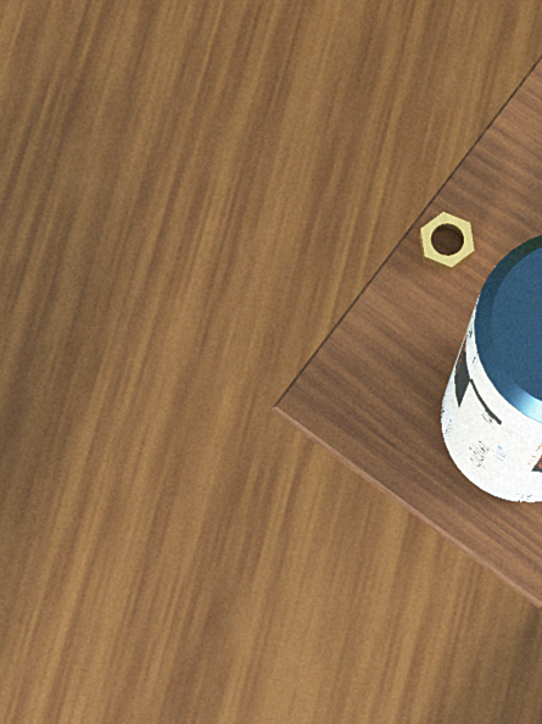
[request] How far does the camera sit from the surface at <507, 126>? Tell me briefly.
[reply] Maybe 679 millimeters.
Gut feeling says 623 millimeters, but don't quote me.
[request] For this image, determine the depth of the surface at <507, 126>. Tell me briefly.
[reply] Roughly 679 millimeters from the viewpoint.
